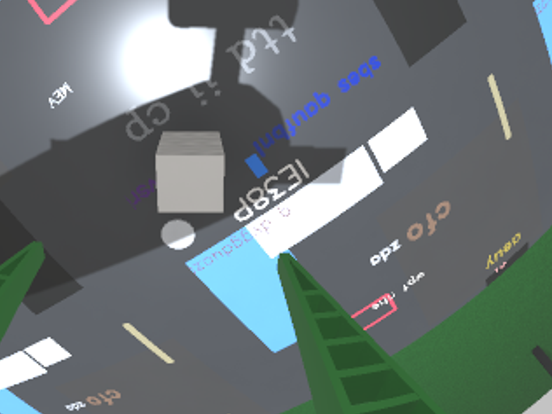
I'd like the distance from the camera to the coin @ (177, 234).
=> The depth is 8.7 in.
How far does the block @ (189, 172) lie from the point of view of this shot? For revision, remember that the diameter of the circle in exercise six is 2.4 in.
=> I'd say 6.5 in.
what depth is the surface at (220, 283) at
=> It's 9.7 in away.
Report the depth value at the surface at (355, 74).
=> The depth is 7.9 in.
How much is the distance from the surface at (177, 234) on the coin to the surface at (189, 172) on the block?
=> My estimate is 2.7 in.
